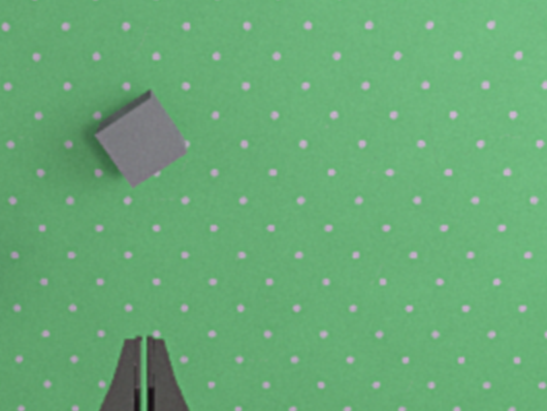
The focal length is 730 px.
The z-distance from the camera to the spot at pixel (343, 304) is 44.5 centimetres.
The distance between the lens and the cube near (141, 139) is 36.2 centimetres.
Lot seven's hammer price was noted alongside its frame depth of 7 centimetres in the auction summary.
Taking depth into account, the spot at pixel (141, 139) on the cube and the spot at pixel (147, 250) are 8 centimetres apart.
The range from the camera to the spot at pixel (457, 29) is 40.7 centimetres.
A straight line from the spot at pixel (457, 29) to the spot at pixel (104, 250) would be 22.8 centimetres long.
